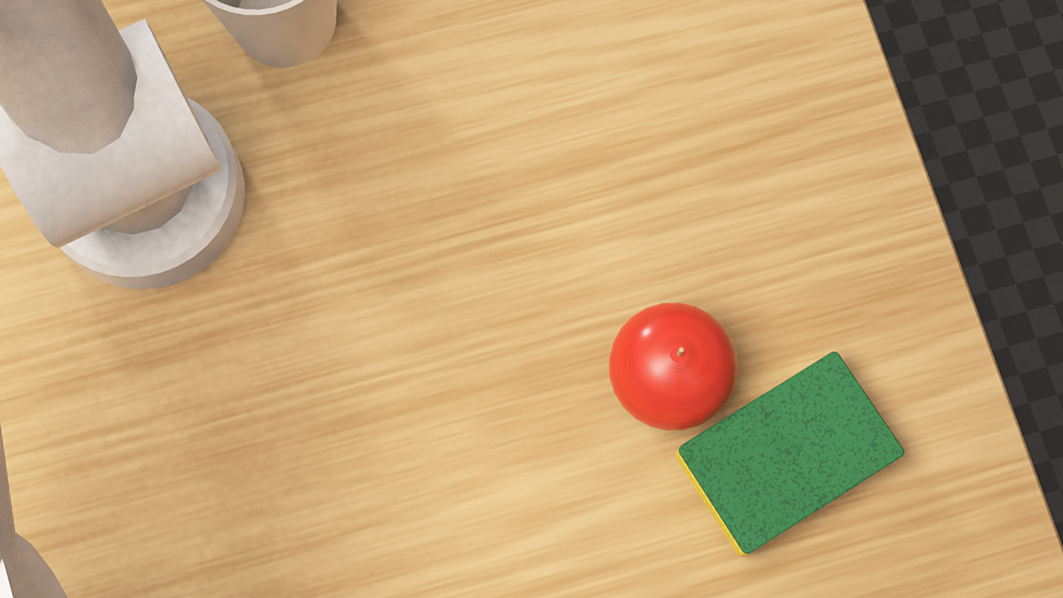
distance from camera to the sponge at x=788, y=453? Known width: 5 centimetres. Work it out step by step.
True size = 5.0 cm, as given
Opposite edges: (755, 399), (823, 506)
Size in the image = sqrt((823 - 755)**2 + (506 - 399)**2) = 127 px
Focal length ~ 1510 px
Depth = focal length * true size / size in the image = 1510 * 5.0 / 127 = 59.4 cm
